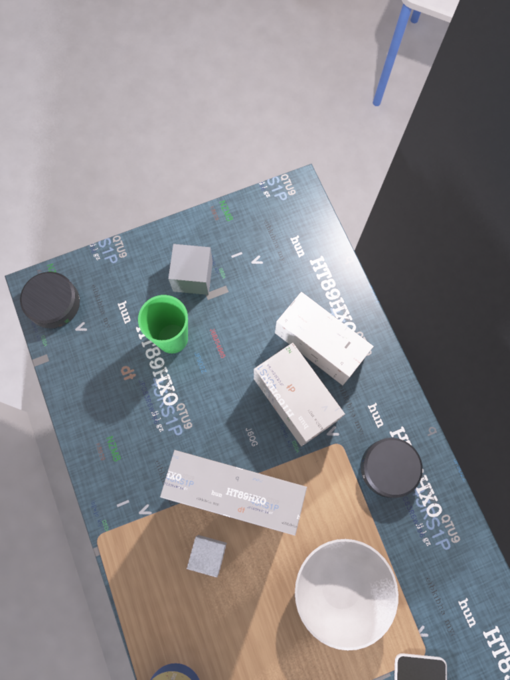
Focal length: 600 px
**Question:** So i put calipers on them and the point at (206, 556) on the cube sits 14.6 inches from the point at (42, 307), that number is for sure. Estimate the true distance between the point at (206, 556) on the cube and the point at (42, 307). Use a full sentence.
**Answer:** Measured point to point, the point at (206, 556) on the cube and the point at (42, 307) are 14.6 inches apart.

